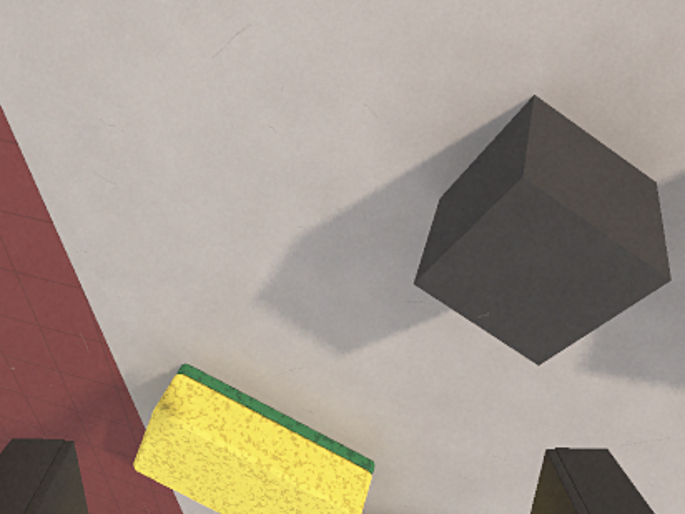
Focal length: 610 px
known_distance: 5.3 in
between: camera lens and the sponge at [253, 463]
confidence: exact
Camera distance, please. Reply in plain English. Based on your figure, 5.3 in.
